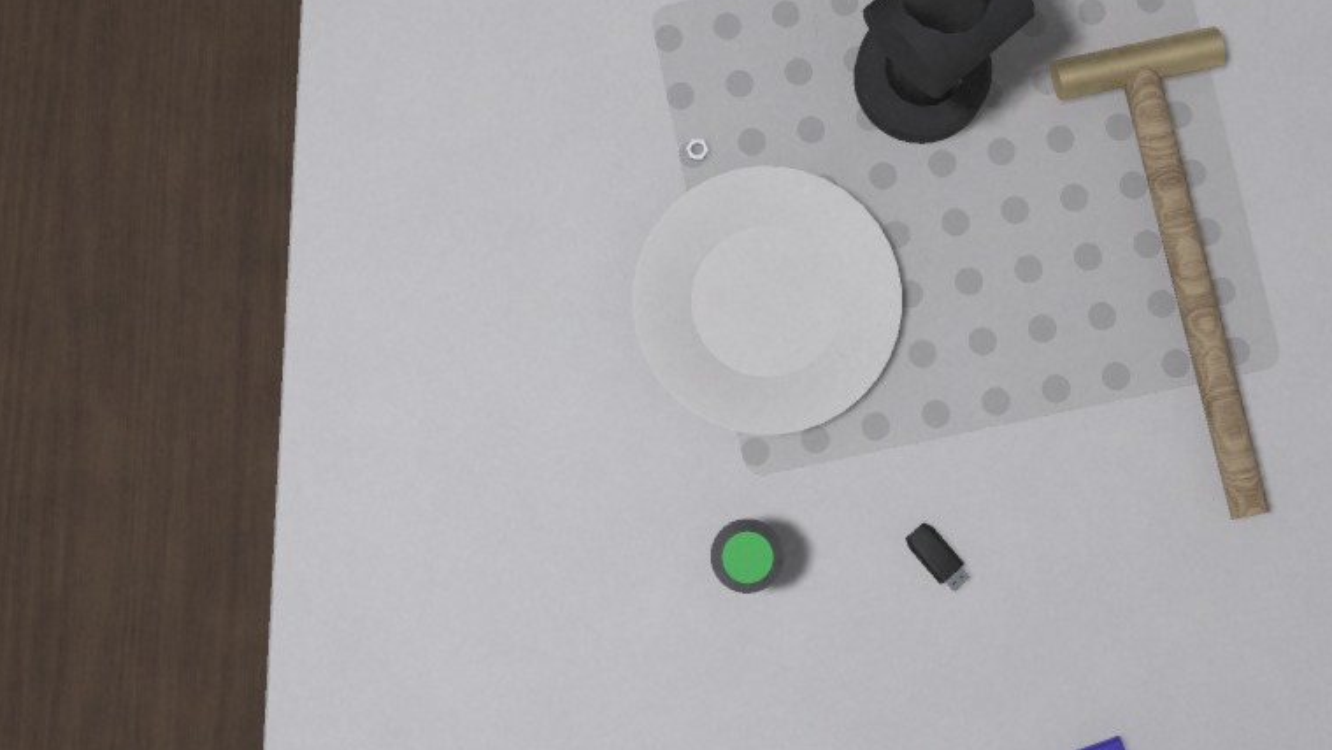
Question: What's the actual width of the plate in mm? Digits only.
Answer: 174

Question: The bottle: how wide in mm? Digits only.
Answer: 44

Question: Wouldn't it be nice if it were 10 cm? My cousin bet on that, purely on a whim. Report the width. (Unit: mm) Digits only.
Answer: 44

